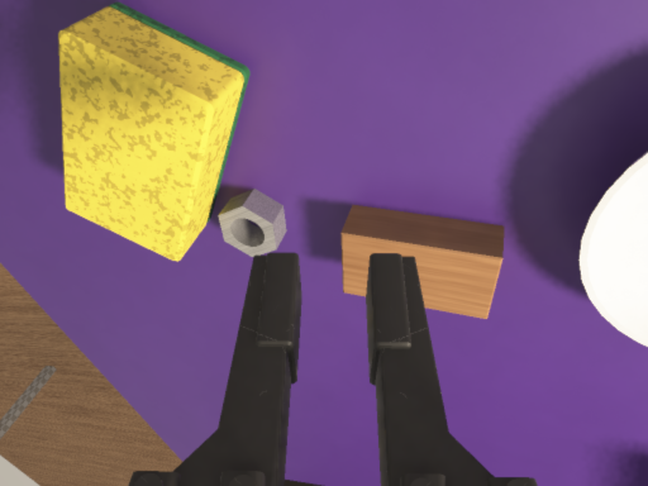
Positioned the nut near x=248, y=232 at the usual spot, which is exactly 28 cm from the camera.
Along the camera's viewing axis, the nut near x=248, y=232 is 28 cm out.
